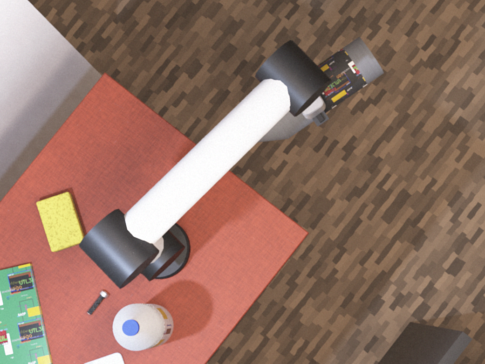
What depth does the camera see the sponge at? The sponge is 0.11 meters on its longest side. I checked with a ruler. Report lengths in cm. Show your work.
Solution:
Real span ≈ 11.0 cm (as stated)
Endpoints: (53, 196), (69, 247)
Span in the image = √((69 - 53)² + (247 - 196)²) = 53 px
Focal length ≈ 1380 px
Depth = focal length × real span / span in the image = 1380 × 11.0 / 53 = 286.4 cm
